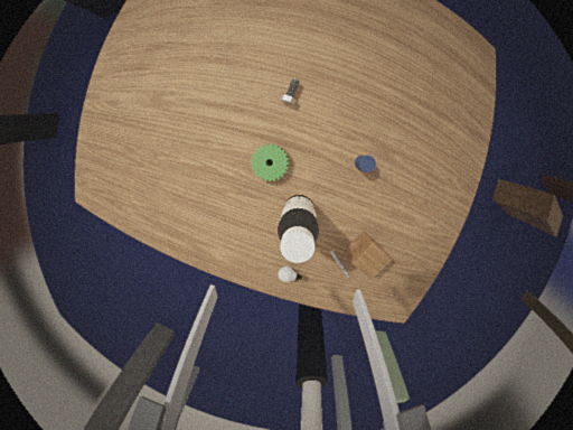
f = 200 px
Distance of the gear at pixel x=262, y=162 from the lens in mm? 268mm.
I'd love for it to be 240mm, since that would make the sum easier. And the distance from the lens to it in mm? 268mm.
